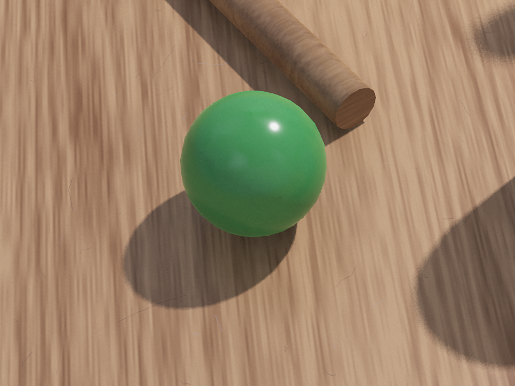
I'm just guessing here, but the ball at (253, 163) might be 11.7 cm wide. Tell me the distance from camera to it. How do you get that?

True span ≈ 6.5 cm
Opposite edges: (188, 196), (318, 131)
Span in pixels = sqrt((318 - 188)^2 + (196 - 131)^2) = 145 px
Focal length ≈ 1470 px
Depth = focal length * true span / span in pixels = 1470 * 6.5 / 145 = 65.9 cm
